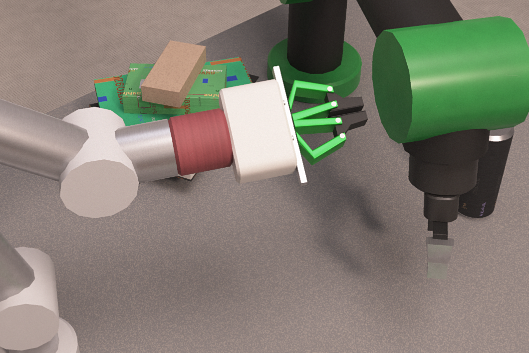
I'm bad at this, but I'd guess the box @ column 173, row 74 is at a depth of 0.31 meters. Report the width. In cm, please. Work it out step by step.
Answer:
Distance from the camera ~ 112.1 cm
Edges: (155, 63), (192, 84)
Size in pixels = sqrt((192 - 155)**2 + (84 - 63)**2) = 43 px
Focal length ~ 860 px
True size = distance from the camera * size in pixels / focal length = 112.1 * 43 / 860 = 5.6 cm
